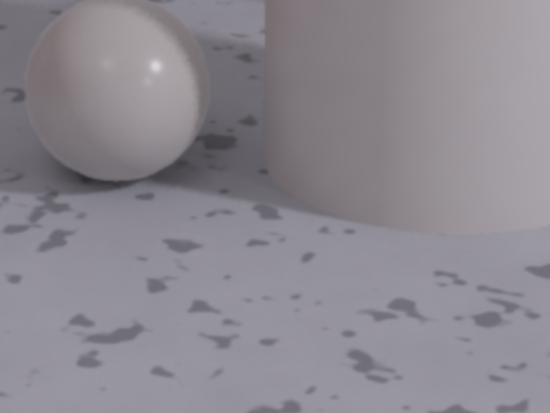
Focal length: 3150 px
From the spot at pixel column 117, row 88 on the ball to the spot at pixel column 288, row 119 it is 38 millimetres.
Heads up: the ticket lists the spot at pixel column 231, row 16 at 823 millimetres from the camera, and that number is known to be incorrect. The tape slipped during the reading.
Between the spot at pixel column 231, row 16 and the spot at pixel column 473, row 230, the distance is 137 millimetres.
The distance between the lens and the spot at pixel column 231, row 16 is 772 millimetres.
